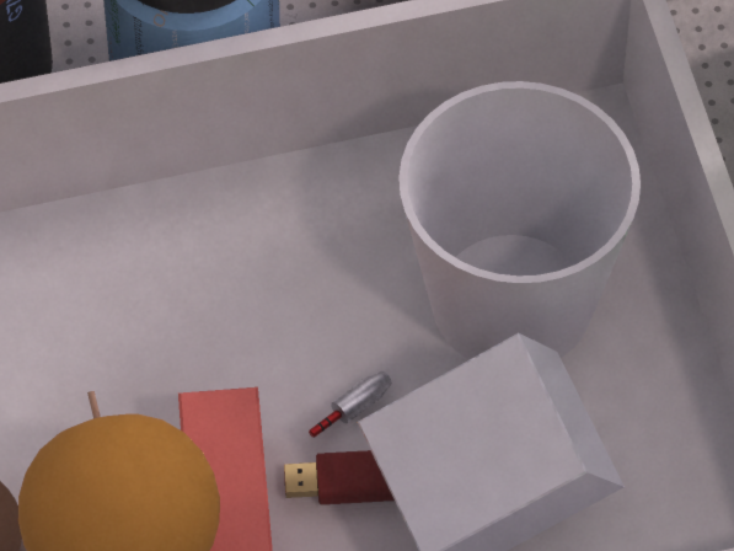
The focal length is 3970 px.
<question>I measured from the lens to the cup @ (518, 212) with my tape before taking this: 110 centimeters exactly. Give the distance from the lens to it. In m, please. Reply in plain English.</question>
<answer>Using the given value, 1.1 metres.</answer>
